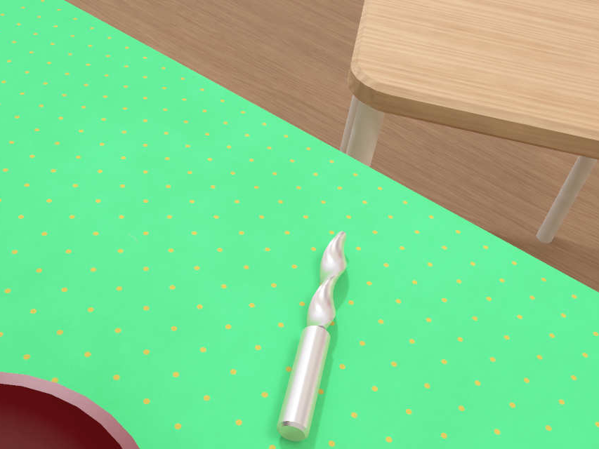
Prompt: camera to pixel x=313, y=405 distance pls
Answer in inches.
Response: 7

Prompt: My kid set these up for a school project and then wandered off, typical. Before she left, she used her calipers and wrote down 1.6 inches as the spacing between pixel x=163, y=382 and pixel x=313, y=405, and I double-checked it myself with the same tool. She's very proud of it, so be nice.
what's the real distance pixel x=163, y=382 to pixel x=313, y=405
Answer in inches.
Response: 1.6

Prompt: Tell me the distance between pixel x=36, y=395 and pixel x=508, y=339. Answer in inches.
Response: 5.4

